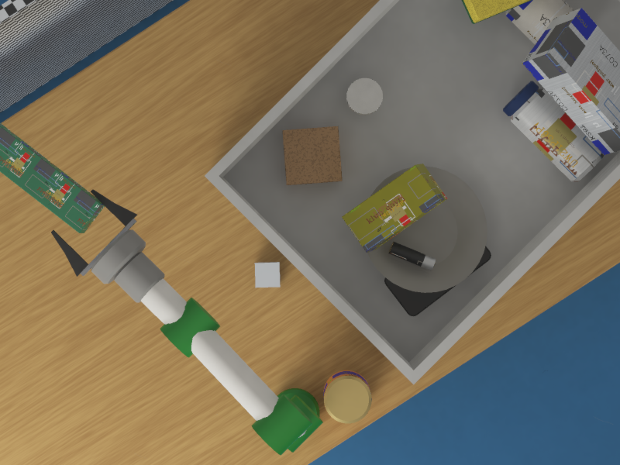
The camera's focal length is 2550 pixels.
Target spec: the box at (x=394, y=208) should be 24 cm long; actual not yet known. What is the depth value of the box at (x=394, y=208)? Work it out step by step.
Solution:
True size: about 13.2 cm
Opposite edges: (355, 235), (433, 180)
Apparent size = sqrt((433 - 355)^2 + (235 - 180)^2) = 95 px
Distance = focal length * true size / apparent size = 2550 * 13.2 / 95 = 354.3 cm
